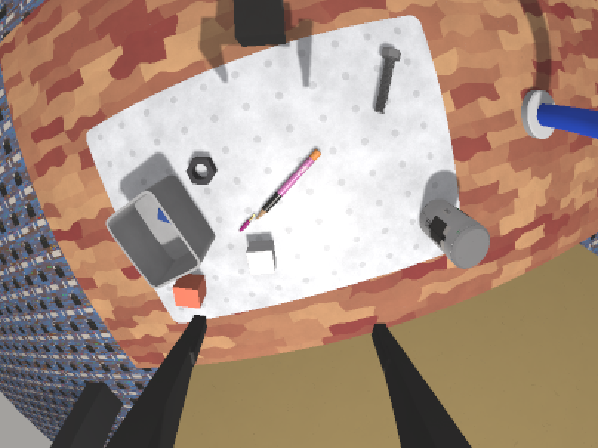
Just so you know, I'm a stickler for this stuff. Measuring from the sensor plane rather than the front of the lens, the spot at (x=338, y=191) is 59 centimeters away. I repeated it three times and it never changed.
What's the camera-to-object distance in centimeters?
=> 59
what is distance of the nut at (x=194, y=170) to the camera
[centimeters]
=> 55.3
